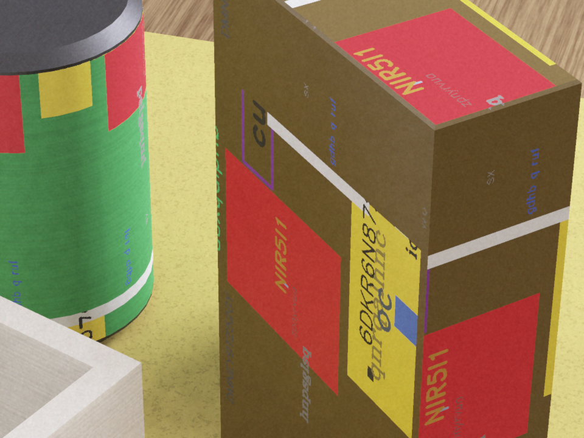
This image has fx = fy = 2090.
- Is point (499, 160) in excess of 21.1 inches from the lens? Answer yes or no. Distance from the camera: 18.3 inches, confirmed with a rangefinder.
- No
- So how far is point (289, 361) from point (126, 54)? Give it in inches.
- 4.5 inches
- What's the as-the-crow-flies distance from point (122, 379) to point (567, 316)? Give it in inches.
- 9.9 inches
